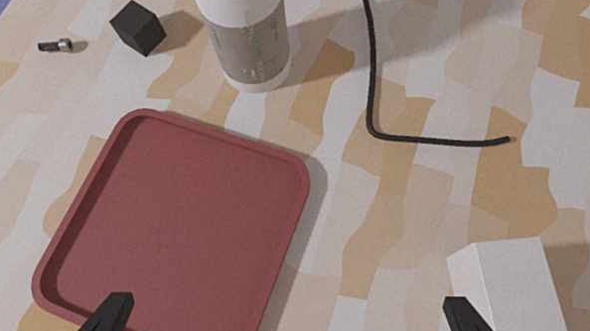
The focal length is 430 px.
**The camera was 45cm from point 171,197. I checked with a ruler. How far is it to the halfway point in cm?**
22.5

